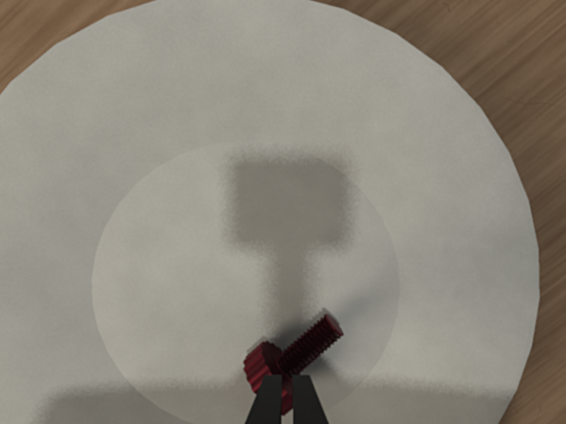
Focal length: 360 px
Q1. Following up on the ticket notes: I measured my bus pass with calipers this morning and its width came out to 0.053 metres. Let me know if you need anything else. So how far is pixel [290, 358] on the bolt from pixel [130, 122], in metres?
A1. about 0.117 metres

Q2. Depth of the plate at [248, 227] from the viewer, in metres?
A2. about 0.161 metres

